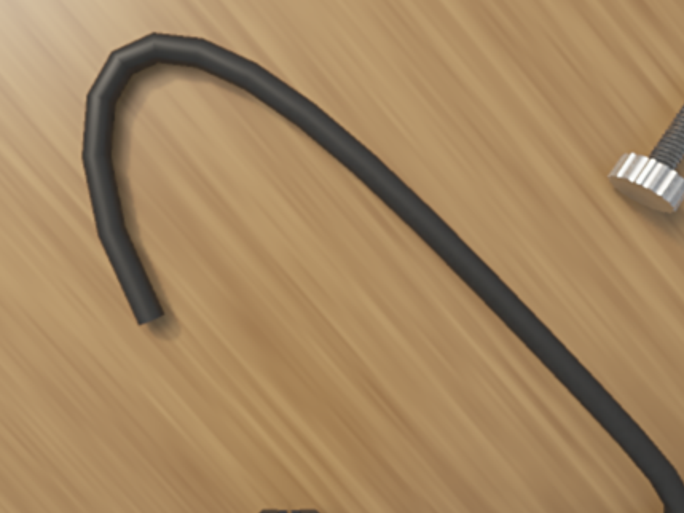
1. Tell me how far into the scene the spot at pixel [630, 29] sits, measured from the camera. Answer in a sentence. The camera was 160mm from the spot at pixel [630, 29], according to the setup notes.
It's 160mm, as stated.
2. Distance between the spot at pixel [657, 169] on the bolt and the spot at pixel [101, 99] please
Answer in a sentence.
I get 107mm.
